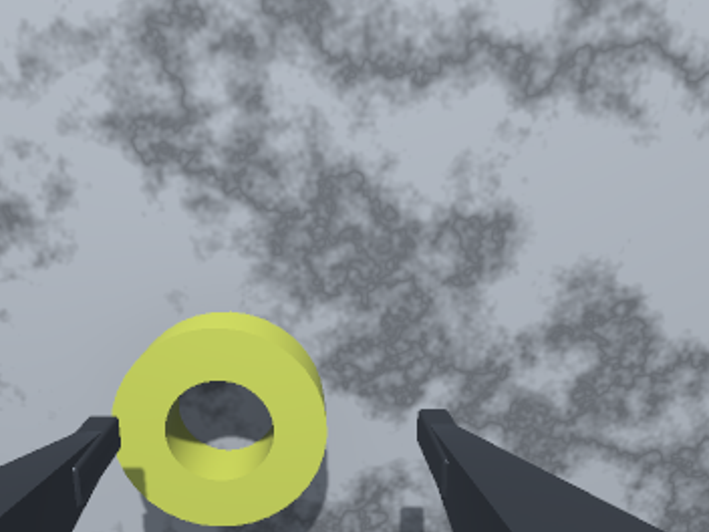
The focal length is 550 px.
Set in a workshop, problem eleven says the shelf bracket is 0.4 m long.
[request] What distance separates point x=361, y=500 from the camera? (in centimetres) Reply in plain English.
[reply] About 18.5 cm.
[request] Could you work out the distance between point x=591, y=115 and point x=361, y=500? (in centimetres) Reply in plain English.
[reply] 14.2 cm
